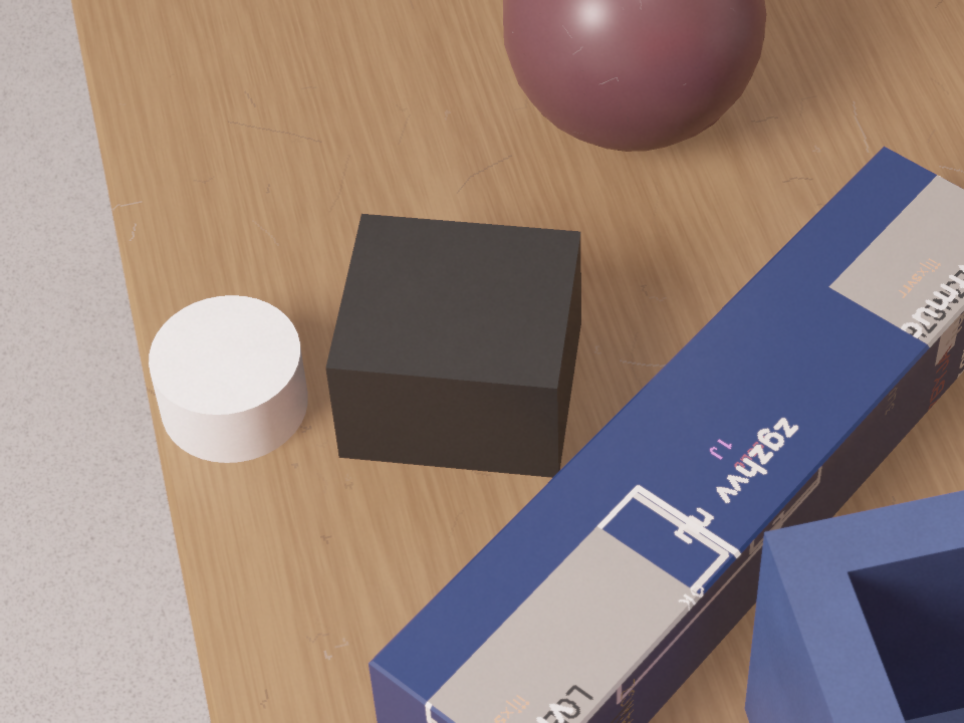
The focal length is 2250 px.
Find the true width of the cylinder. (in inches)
1.5 inches
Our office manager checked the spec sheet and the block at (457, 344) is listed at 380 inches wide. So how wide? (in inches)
I think there's been a mix-up: it looks like 2.5 inches, not 380 inches.
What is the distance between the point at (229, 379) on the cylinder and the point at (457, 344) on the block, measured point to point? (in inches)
2.4 inches
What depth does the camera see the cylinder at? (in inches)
22.5 inches
